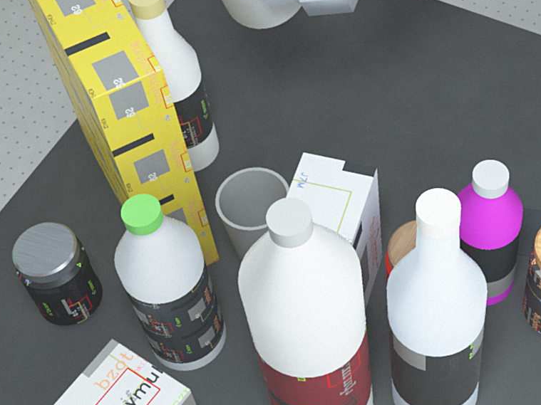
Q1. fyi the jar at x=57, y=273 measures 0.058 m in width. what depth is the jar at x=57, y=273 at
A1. 0.951 m

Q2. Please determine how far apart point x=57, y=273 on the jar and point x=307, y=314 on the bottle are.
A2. 0.303 m

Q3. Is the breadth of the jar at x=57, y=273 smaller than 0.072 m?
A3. Yes

